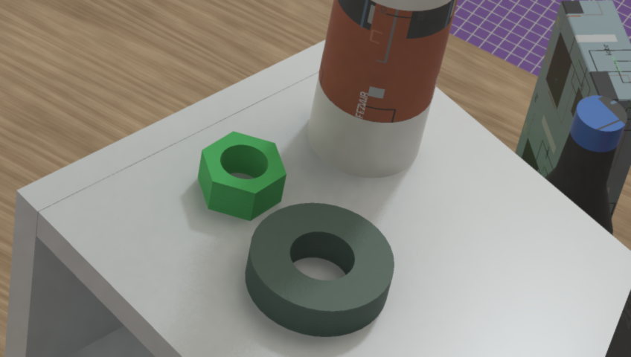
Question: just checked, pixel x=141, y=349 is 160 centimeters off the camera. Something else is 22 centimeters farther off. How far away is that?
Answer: 182 centimeters

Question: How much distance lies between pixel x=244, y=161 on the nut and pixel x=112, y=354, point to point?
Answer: 20.6 centimeters

